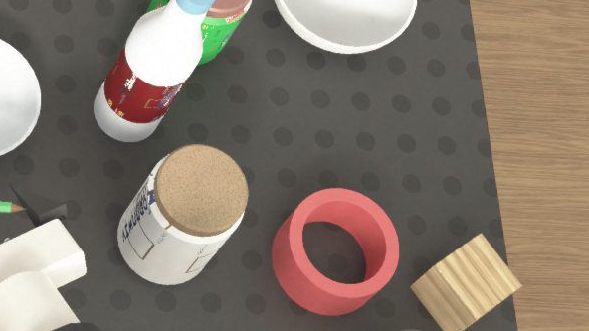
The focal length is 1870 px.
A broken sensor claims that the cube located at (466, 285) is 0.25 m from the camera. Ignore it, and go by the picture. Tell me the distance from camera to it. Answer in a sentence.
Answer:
The distance from the camera to the cube located at (466, 285) is 1.61 m.
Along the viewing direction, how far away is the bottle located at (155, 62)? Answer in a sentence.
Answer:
The z-distance from the camera to the bottle located at (155, 62) is 1.5 m.
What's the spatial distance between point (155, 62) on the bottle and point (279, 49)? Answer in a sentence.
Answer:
Measured in 3D, the distance from point (155, 62) on the bottle to point (279, 49) is 0.24 m.
